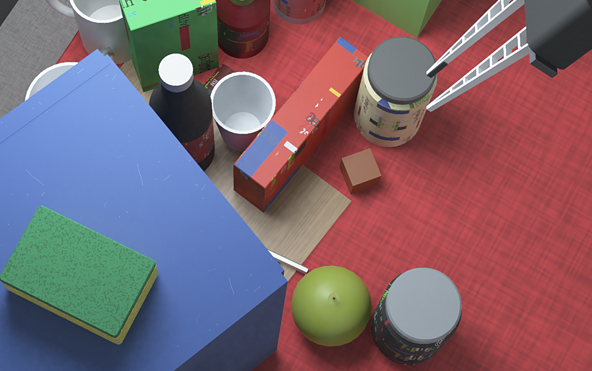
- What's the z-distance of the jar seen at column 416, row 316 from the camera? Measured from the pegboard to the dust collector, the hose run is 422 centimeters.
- approximately 121.4 centimeters
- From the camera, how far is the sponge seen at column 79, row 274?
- approximately 96.9 centimeters
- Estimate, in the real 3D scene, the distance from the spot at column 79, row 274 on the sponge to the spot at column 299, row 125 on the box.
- approximately 38.8 centimeters
